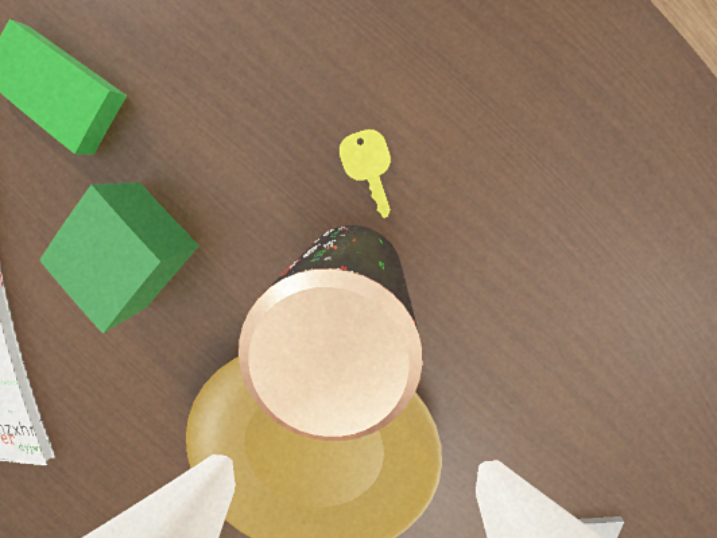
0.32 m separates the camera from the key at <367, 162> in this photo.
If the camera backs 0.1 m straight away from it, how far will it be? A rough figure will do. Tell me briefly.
That would be 0.42 m.
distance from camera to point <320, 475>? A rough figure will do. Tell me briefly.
The depth is 0.36 m.
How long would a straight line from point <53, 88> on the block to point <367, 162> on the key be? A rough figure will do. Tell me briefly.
I get 0.24 m.
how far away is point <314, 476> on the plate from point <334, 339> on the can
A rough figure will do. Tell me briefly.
It comes to 0.24 m.
